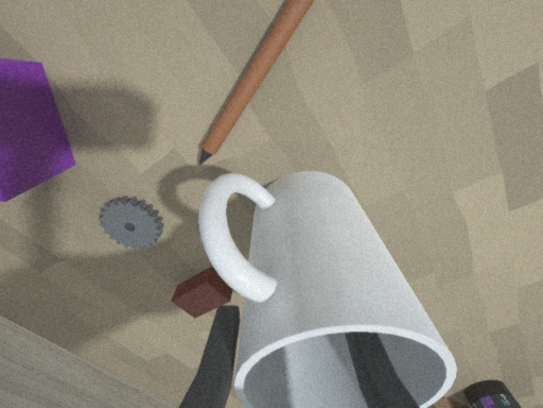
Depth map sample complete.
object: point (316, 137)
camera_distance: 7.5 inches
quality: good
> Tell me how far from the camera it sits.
7.5 inches
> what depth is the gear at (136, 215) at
8.5 inches
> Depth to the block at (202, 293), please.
9.8 inches
